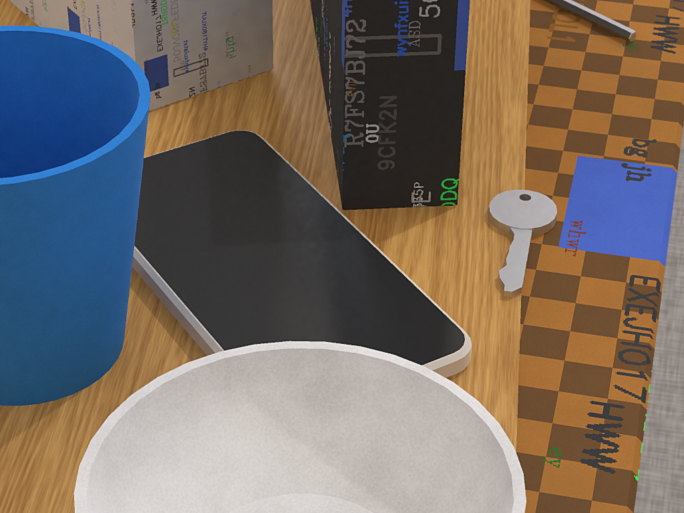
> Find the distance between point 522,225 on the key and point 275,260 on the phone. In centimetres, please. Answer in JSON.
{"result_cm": 8.4}
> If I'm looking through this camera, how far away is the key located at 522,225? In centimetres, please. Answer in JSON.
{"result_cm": 57}
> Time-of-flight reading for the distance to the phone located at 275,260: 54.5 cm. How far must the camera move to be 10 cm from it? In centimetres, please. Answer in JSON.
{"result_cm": 44.5}
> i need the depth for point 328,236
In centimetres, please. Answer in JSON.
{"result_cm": 55.6}
